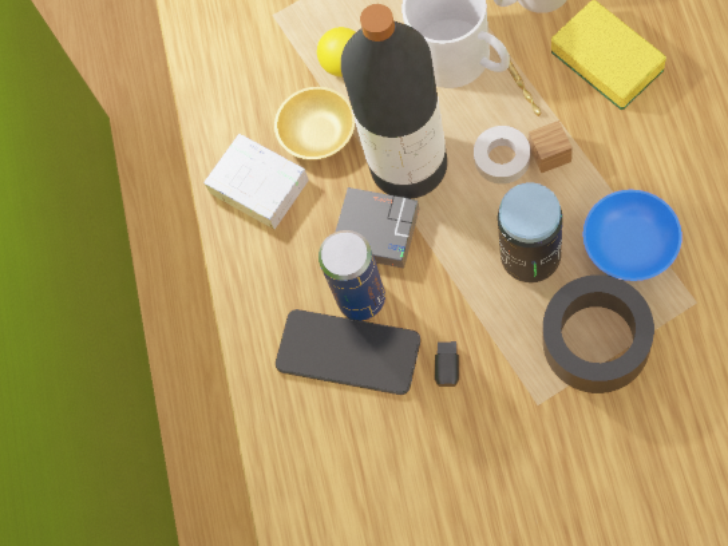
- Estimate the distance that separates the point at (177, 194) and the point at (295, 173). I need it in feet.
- 2.5 ft
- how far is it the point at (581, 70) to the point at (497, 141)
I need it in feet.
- 0.4 ft
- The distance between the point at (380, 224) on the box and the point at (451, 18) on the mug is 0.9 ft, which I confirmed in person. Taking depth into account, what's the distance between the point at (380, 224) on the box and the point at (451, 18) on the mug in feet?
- 0.9 ft
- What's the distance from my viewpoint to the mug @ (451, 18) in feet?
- 5 ft
